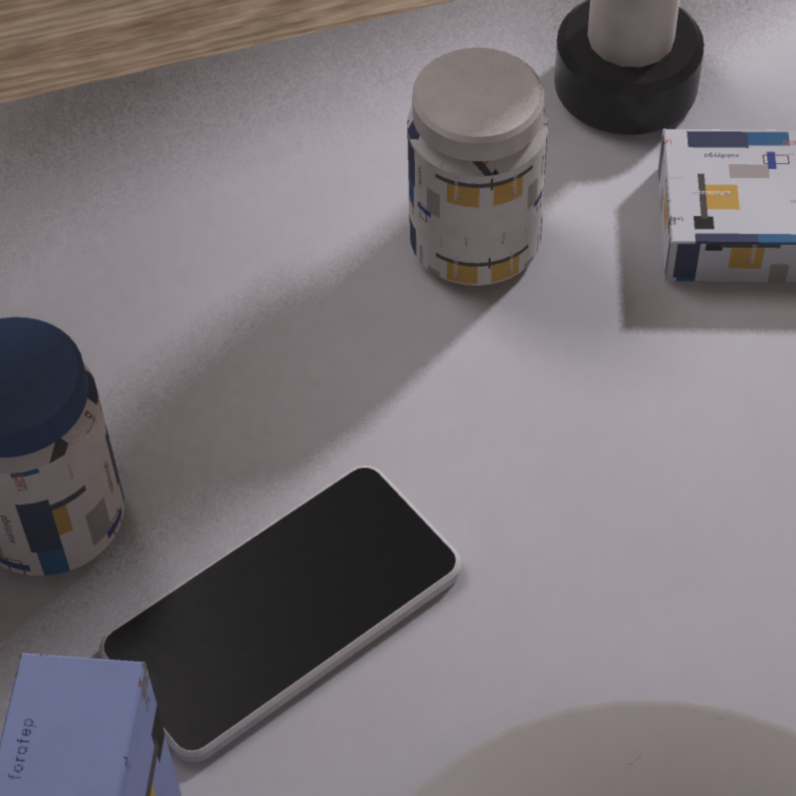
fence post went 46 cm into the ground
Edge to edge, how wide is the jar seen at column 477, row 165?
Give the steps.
Depth ≈ 84.5 cm
Edge pixels: (408, 166), (544, 166)
Size in the image = 544 - 408 = 136 px
Focal length ≈ 1940 px
Physical size = depth · size in the image / focal length = 84.5 · 136 / 1940 = 5.9 cm
